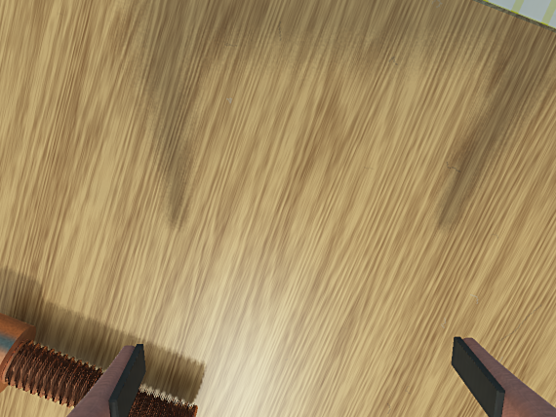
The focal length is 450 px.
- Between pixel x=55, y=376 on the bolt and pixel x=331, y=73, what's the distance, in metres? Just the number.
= 0.169
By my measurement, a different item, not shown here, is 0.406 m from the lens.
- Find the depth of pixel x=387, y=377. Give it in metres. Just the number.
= 0.21
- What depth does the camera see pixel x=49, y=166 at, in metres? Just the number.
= 0.187
